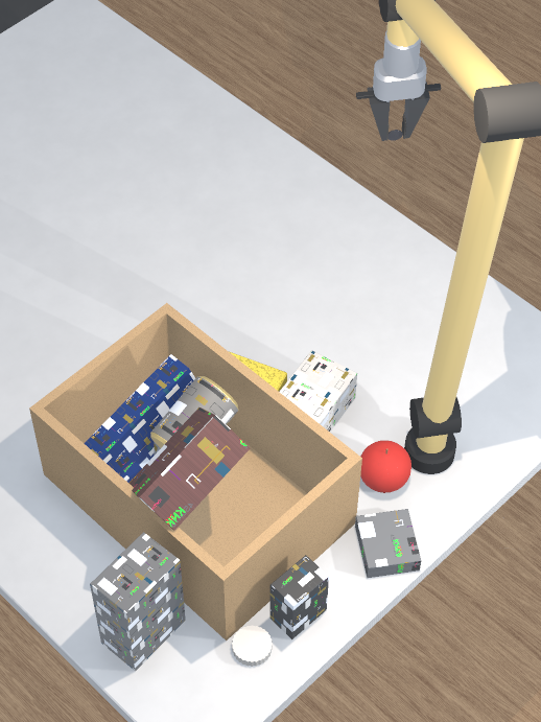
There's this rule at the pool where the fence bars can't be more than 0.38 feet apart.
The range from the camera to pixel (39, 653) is 9.8 feet.
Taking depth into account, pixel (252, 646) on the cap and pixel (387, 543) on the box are 0.8 feet apart.
